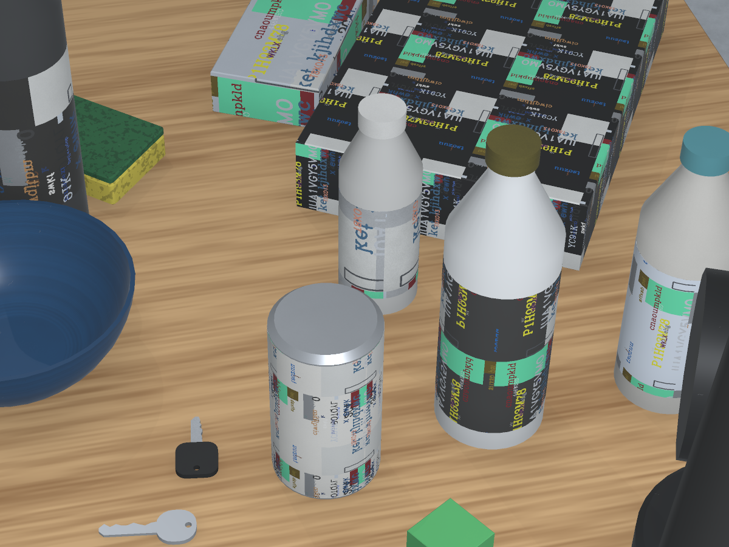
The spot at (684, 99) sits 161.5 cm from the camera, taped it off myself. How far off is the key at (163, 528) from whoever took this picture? It's 121.4 cm away.
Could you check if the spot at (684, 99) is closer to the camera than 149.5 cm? no
